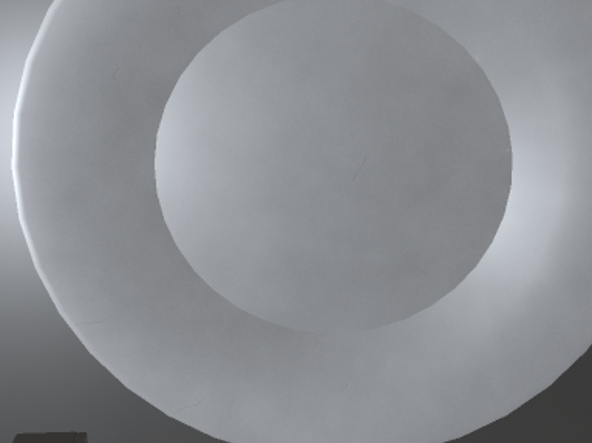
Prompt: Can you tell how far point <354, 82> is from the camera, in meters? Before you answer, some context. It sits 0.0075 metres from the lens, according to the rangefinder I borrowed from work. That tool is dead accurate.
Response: About 0.348 metres, going by the photo. Is 0.0075 metres a typo?

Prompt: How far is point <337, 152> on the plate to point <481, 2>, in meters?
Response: 0.078 metres.

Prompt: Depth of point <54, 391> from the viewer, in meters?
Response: 0.408 metres.

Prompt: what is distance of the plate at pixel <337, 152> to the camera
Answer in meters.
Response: 0.358 metres.

